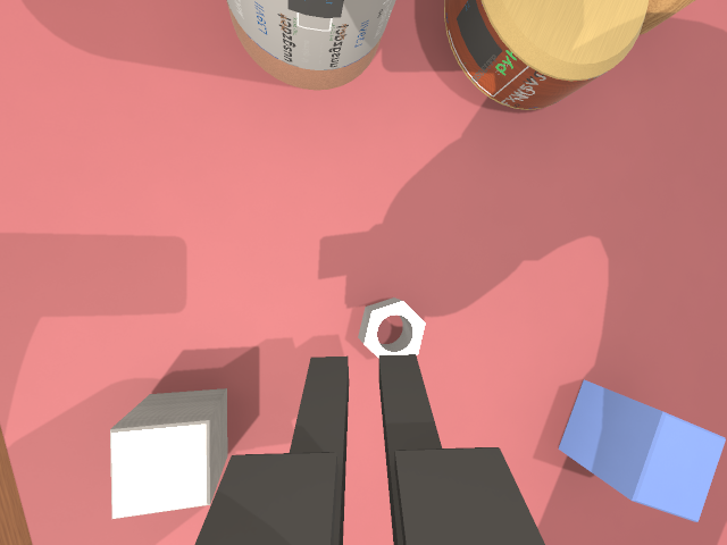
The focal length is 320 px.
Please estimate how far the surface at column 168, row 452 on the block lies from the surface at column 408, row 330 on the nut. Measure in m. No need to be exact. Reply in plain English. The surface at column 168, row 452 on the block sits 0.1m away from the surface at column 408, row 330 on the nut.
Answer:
Between the surface at column 168, row 452 on the block and the surface at column 408, row 330 on the nut, the distance is 0.1m.
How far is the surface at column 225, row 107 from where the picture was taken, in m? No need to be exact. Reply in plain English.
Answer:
Seen from the camera, the surface at column 225, row 107 lies at a depth of 0.13m.
